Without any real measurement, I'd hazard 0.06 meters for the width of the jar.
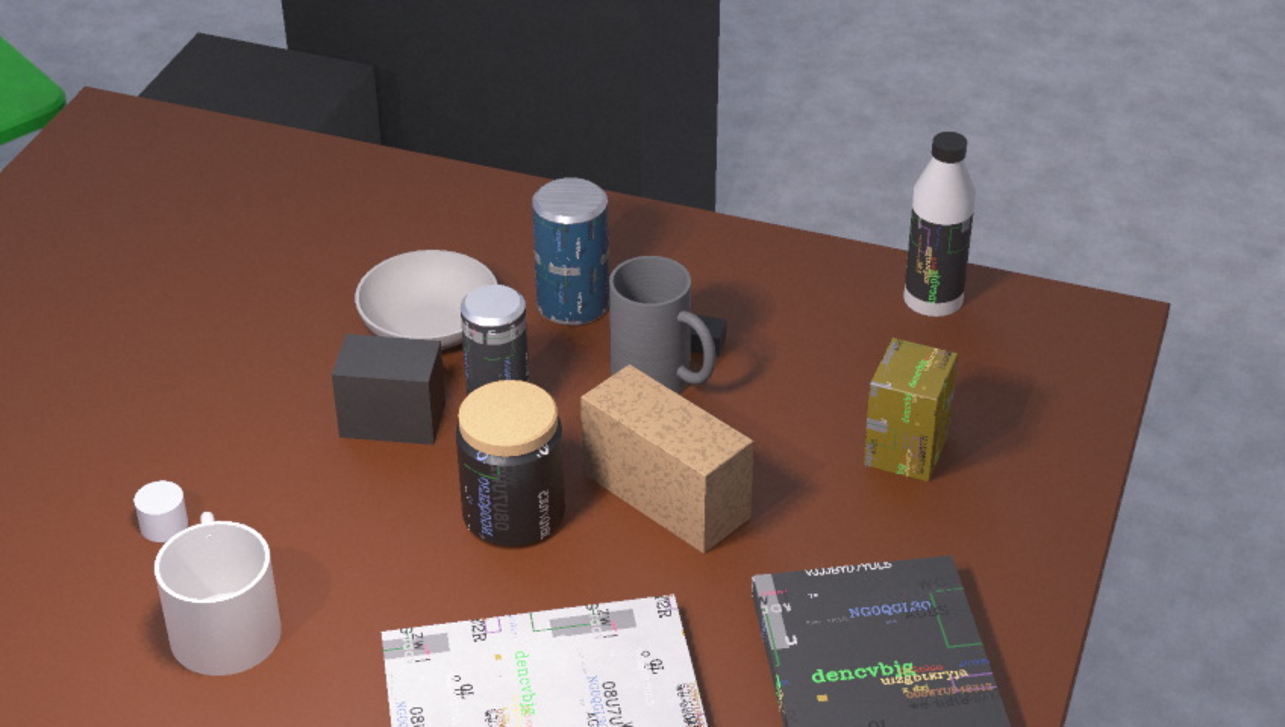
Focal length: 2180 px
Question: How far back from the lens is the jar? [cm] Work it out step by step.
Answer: Real size ≈ 8.2 cm
Edge pixels: (457, 465), (562, 460)
Apparent size = √((562 − 457)² + (465 − 460)²) = 105 px
Depth = focal length × real size / apparent size = 2180 × 8.2 / 105 = 170.2 cm
